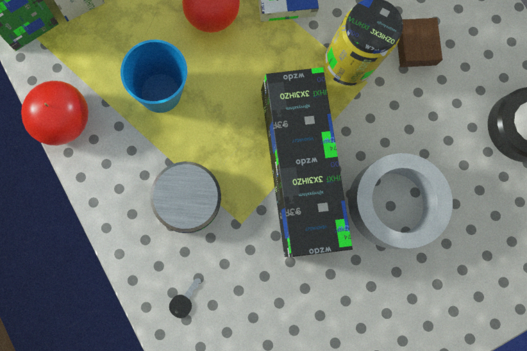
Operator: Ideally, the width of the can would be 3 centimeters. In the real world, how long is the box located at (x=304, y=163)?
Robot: That's around 21.2 centimeters.
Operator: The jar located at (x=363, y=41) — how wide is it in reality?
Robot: My estimate is 6.1 centimeters.
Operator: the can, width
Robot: Somewhere near 8.4 centimeters.
